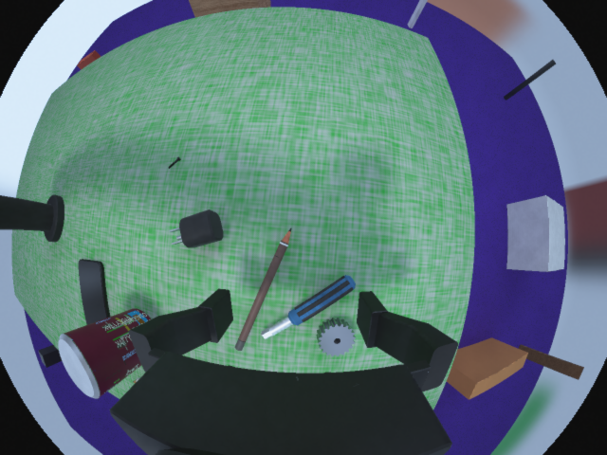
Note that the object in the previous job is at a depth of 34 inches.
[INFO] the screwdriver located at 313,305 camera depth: 7.1 inches.
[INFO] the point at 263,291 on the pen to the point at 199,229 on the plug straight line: 3.3 inches.
